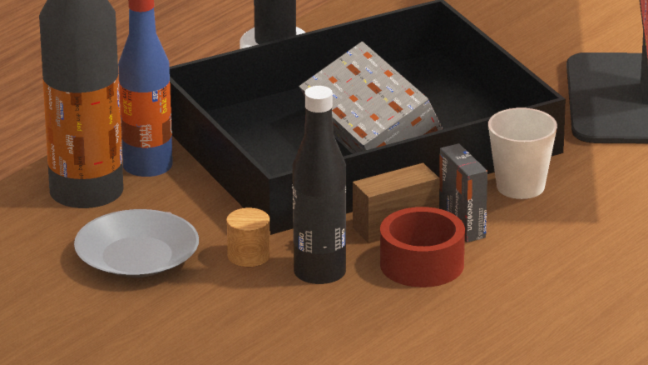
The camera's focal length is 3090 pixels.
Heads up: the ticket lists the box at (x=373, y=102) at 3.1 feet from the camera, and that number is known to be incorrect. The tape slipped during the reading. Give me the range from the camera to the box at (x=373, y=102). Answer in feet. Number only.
12.2
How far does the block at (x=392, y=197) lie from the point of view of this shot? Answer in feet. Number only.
11.7
